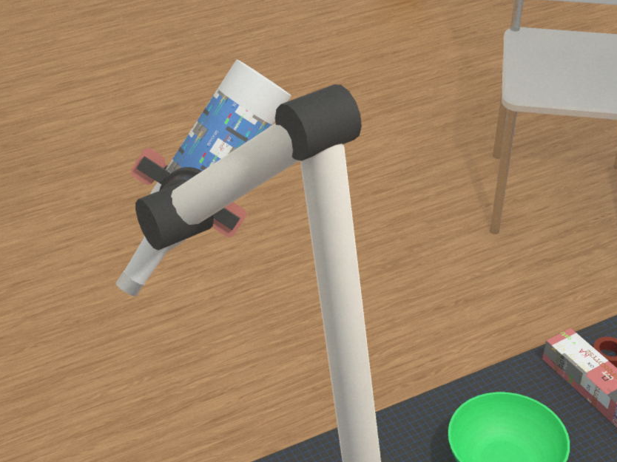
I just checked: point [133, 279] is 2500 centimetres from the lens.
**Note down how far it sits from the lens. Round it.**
Roughly 128 centimetres. The 2500 centimetres figure must have the wrong number or unit.

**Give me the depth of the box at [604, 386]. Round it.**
147 centimetres.

